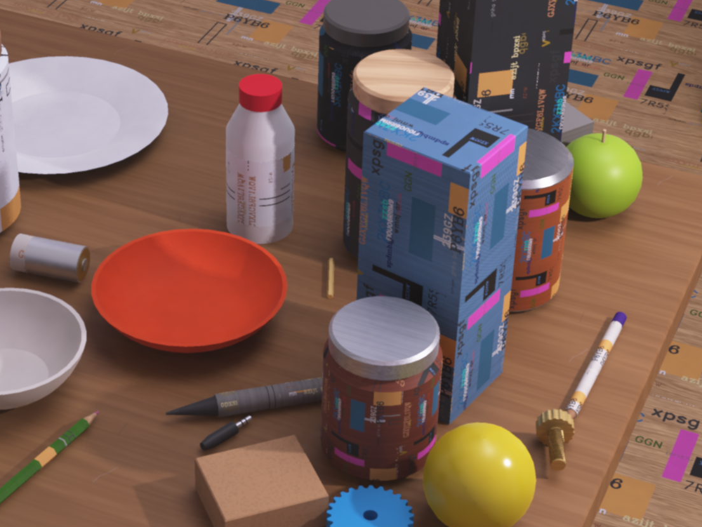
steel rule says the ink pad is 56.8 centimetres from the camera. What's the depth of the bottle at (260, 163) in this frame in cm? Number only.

130.6

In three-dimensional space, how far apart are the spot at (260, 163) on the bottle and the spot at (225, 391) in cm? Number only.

18

